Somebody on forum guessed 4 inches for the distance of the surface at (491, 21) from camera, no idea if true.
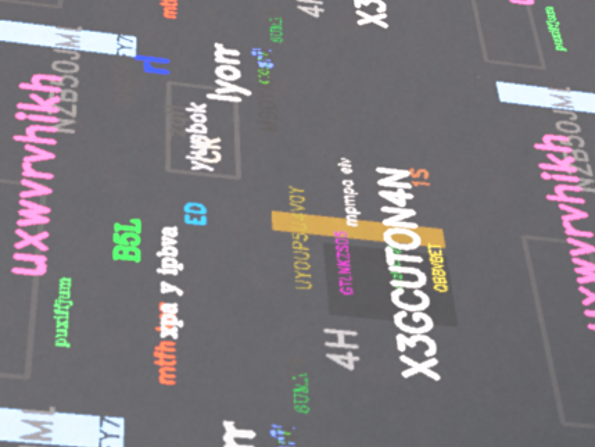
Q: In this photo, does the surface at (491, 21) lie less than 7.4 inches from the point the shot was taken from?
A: no
